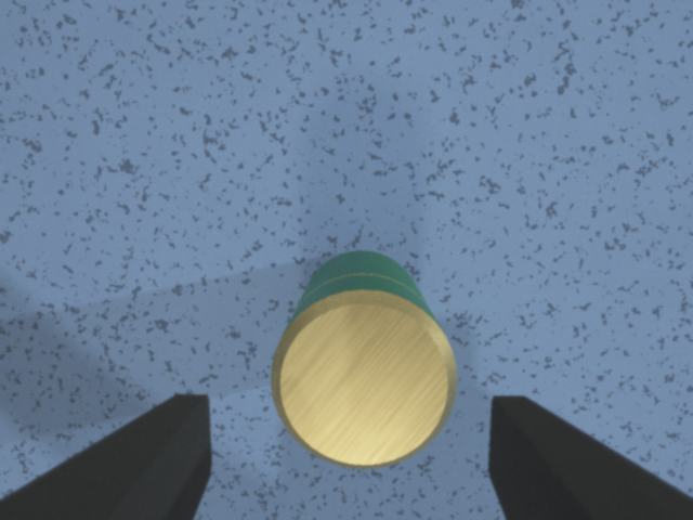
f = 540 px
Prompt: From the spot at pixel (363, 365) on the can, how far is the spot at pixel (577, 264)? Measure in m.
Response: ~0.17 meters

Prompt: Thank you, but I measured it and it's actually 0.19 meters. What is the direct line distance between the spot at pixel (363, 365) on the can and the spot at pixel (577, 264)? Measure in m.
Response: 0.19 meters

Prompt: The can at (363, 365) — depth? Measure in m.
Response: ~0.2 meters

